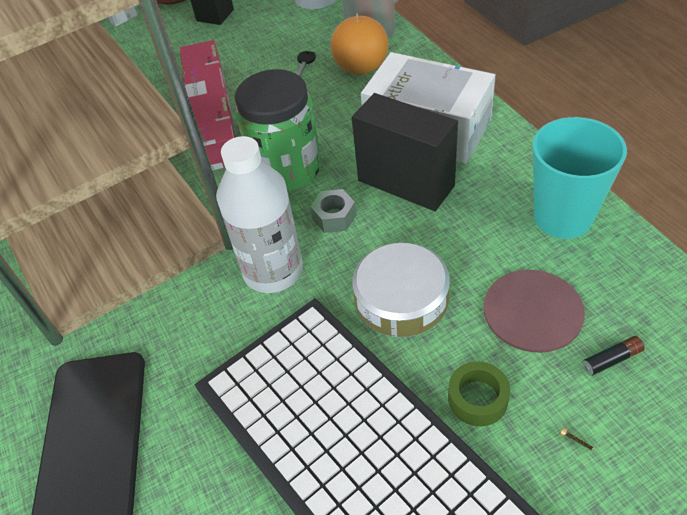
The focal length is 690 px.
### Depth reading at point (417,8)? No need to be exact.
The camera is 2.32 m from point (417,8).

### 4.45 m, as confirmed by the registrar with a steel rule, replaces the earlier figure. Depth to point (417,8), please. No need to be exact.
It's 4.45 m, as stated.

